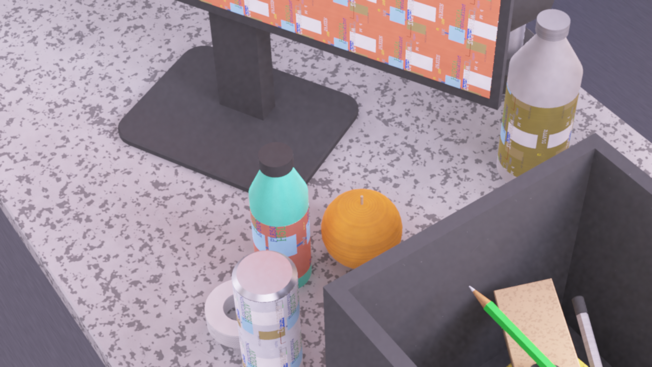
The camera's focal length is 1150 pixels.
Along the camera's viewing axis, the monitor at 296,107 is 1231 millimetres out.
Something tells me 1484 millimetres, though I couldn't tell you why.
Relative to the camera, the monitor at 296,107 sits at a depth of 1231 millimetres.
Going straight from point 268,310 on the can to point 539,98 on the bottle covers 339 millimetres.
